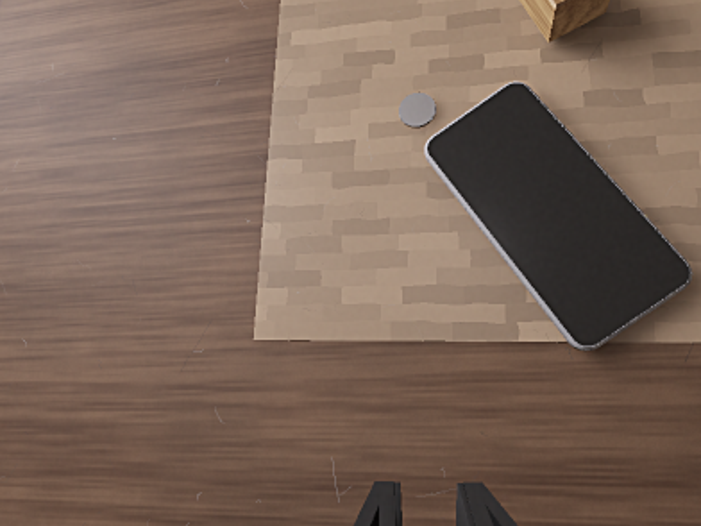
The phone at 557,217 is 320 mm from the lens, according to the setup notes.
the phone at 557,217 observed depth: 320 mm
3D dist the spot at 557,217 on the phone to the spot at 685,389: 131 mm
